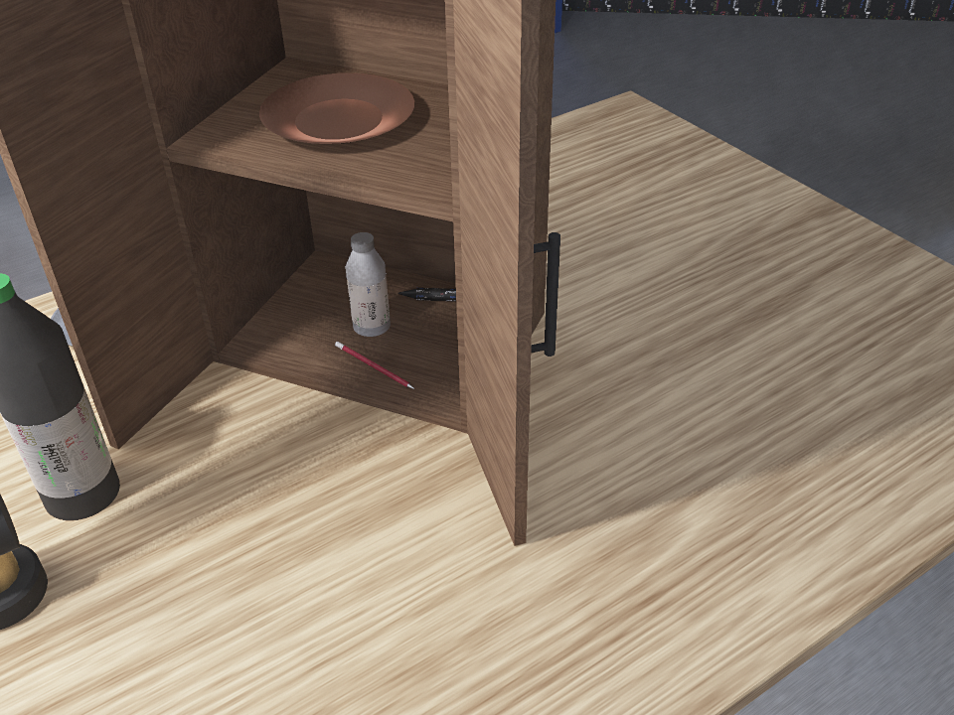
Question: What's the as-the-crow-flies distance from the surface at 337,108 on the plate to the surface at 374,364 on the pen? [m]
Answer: 0.334 metres

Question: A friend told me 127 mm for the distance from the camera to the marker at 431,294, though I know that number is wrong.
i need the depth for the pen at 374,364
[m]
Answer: 1.298 metres

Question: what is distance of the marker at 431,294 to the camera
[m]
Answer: 1.4 metres

